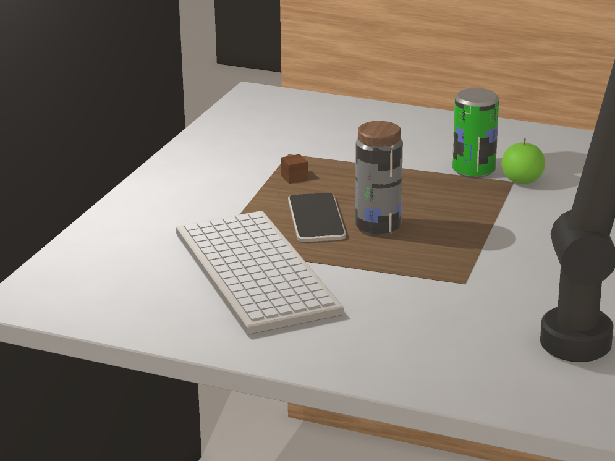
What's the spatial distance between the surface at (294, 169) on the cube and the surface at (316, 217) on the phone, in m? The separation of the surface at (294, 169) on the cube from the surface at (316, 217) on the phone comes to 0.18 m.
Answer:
0.18 m.
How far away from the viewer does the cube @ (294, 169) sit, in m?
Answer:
2.96 m.
